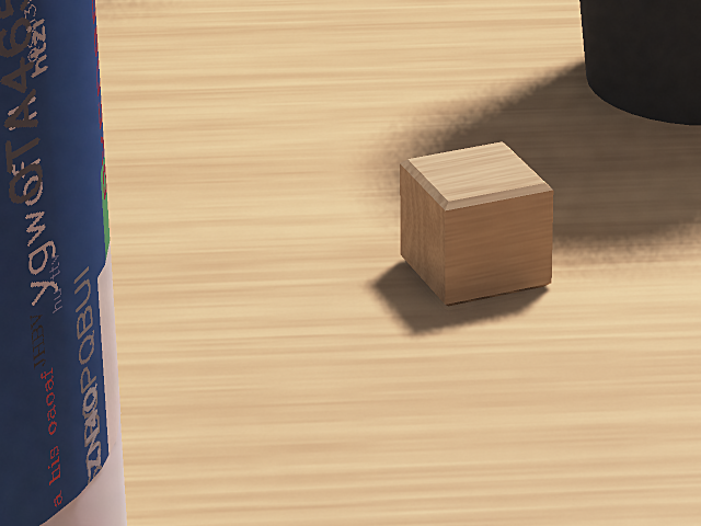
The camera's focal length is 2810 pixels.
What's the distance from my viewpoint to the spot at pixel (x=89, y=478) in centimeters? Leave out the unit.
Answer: 39.6
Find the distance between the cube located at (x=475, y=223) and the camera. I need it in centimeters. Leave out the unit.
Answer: 51.7
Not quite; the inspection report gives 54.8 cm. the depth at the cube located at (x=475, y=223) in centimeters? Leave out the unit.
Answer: 54.8
